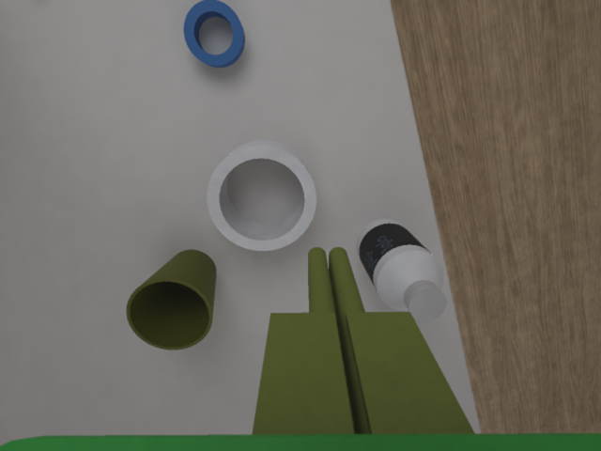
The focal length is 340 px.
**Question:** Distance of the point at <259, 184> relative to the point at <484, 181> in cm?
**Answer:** 127.2 cm

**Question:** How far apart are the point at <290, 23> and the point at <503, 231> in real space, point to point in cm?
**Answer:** 143.7 cm

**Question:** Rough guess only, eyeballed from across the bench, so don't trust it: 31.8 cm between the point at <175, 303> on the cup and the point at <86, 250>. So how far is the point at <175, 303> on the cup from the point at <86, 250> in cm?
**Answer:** 11.1 cm

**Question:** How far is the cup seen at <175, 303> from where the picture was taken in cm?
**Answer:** 35.2 cm

